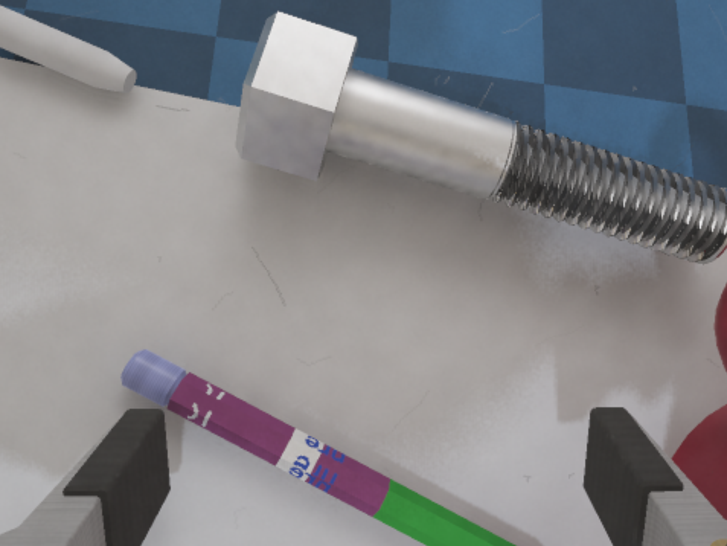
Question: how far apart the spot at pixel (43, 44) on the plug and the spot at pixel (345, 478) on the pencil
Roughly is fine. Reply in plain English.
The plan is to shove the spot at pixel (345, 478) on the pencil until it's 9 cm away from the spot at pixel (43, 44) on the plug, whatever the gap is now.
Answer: Measured in 3D, the distance from the spot at pixel (43, 44) on the plug to the spot at pixel (345, 478) on the pencil is 12 cm.

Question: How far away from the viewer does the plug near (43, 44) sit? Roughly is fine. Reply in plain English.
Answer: The range from the camera to the plug near (43, 44) is 14 cm.

